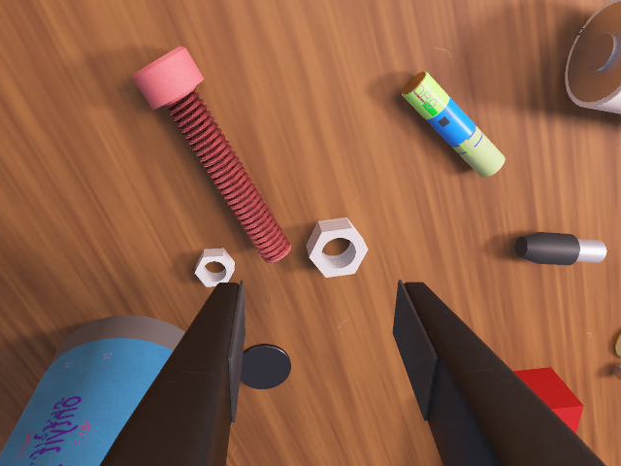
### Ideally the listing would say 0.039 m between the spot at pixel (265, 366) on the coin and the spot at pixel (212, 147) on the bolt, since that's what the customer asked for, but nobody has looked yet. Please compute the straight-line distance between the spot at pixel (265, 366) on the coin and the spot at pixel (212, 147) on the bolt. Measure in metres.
0.102 m

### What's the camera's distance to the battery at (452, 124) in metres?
0.161 m

